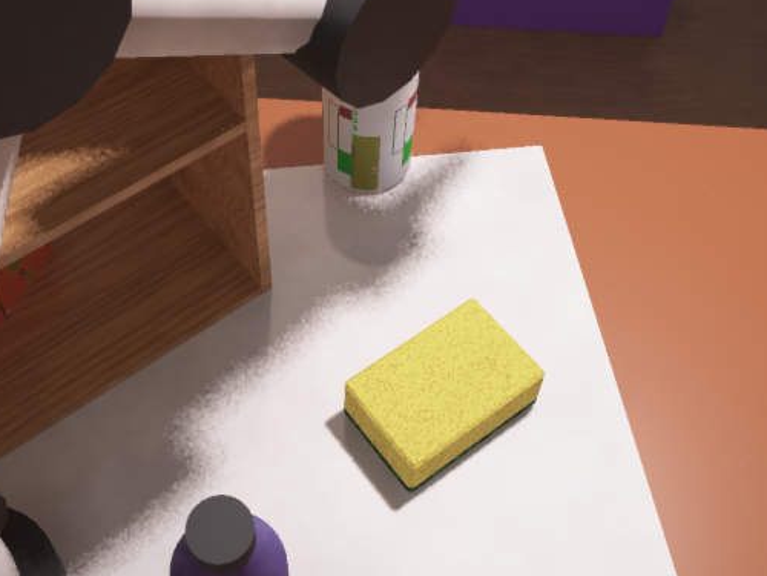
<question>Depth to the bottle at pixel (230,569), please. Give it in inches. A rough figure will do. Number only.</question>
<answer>18</answer>
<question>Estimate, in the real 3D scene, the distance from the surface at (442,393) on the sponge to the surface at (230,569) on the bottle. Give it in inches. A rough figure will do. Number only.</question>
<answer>9</answer>
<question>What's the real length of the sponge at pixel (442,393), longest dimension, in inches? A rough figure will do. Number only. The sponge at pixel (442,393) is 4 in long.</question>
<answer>4</answer>
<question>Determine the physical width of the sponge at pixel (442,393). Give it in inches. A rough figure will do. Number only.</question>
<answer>3</answer>
